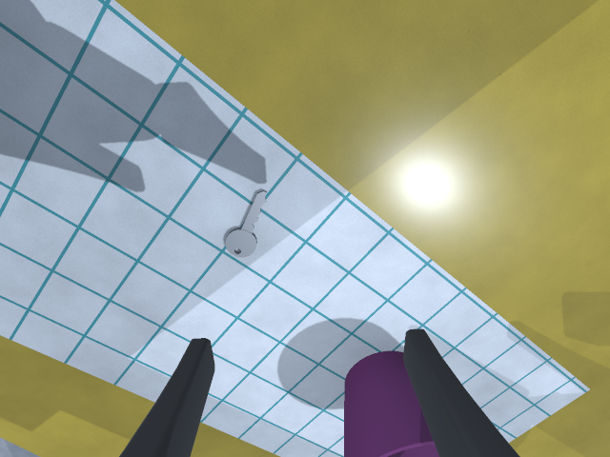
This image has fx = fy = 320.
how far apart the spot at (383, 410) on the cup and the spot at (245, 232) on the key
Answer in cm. 13.5 cm
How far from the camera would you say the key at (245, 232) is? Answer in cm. 19.1 cm
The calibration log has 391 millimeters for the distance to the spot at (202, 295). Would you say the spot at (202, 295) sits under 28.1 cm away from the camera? No
